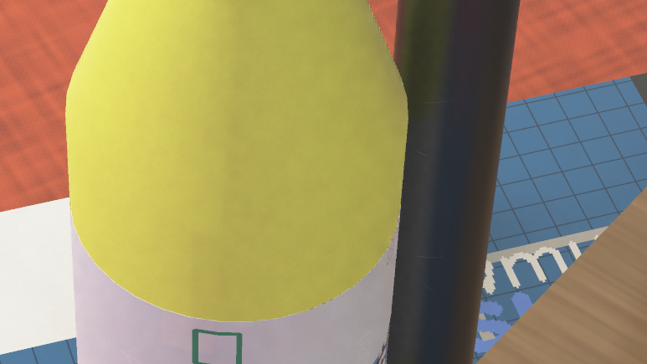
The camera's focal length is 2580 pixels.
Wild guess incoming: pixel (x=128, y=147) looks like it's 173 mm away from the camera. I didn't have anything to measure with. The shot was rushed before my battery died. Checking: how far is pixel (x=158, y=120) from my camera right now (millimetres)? about 424 millimetres
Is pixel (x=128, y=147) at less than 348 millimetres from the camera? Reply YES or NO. NO
